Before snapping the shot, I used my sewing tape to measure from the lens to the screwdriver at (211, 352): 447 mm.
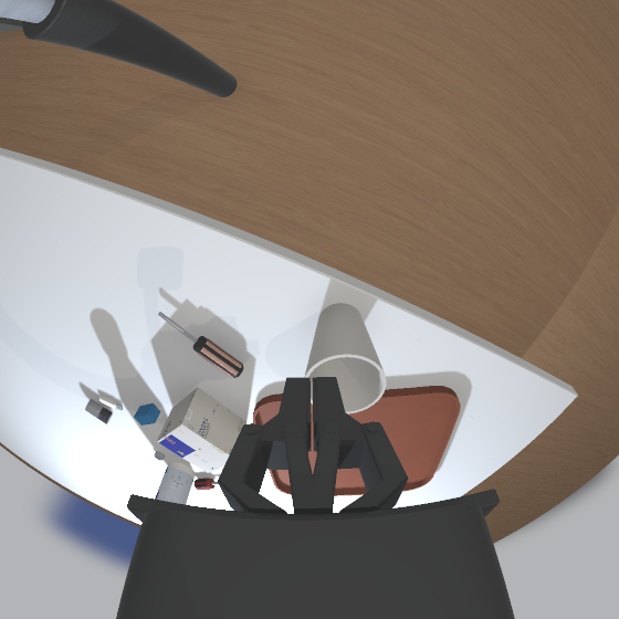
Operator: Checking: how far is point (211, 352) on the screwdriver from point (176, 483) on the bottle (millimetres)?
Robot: 439 mm
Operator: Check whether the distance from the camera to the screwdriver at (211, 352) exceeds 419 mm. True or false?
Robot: true
